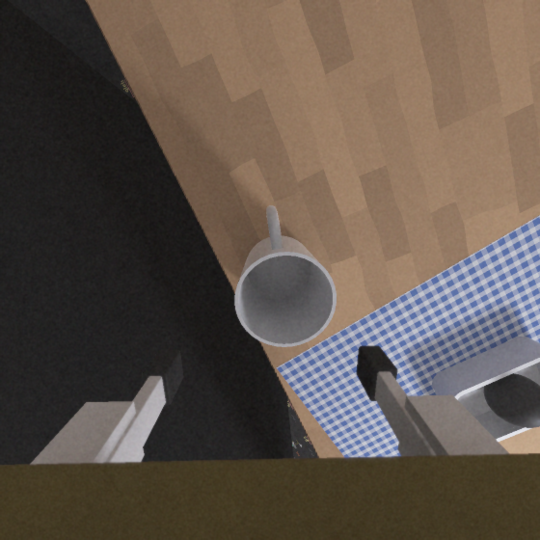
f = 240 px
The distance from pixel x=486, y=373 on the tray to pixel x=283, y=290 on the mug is 11.2 inches.
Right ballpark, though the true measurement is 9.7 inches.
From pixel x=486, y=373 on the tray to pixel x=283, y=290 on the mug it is 9.7 inches.
